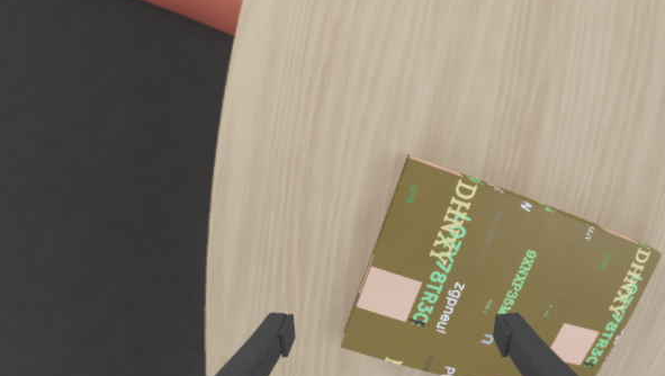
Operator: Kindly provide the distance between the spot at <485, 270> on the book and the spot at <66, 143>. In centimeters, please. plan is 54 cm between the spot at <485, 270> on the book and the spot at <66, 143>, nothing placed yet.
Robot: 52 cm.
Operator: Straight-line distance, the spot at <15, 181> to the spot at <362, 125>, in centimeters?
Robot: 42 cm.
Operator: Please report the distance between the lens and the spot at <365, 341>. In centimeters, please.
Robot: 24.9 cm.
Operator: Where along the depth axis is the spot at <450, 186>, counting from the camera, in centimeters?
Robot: 22.1 cm.
